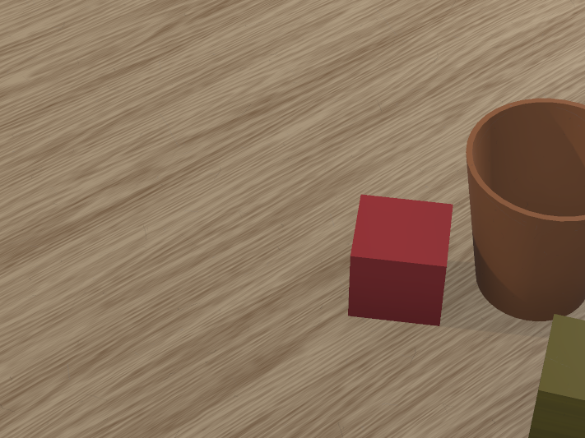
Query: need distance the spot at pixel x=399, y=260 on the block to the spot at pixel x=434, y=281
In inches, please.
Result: Around 0.8 inches.
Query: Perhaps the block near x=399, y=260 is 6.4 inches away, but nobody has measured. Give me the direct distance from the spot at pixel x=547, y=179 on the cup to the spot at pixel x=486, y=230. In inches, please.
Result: Around 2.7 inches.
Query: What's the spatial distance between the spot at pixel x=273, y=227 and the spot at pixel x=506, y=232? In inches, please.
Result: Around 5.8 inches.
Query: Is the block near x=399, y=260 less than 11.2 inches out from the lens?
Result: Nope.
